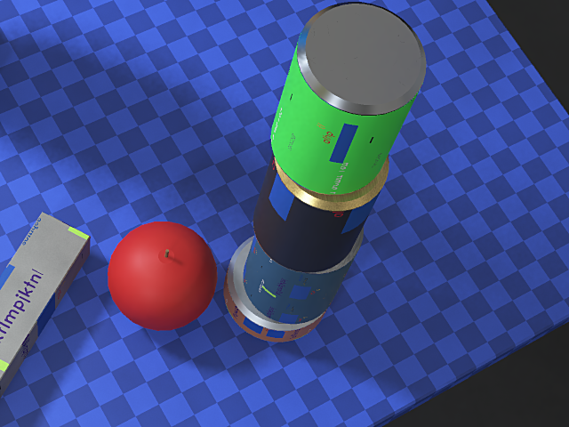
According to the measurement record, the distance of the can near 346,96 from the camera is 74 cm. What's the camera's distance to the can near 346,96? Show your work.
Distance = 74.0 cm (as stated)
There's nothing to calculate: the depth is 74.0 cm.
